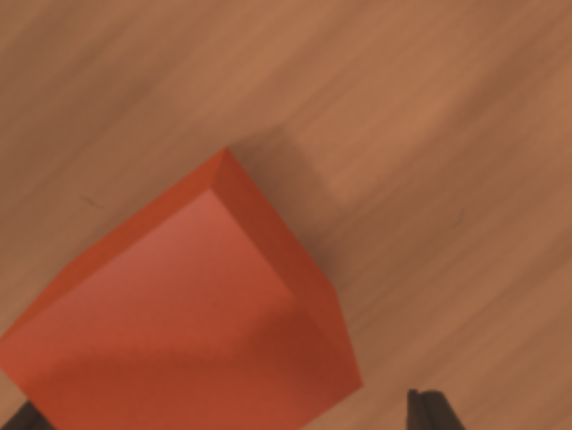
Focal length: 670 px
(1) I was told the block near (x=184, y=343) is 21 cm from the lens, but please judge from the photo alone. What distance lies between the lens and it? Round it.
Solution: 11 cm.
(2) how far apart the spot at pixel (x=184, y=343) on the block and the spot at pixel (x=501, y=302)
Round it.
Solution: 8 cm.
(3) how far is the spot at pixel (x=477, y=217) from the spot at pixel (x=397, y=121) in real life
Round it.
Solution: 3 cm.
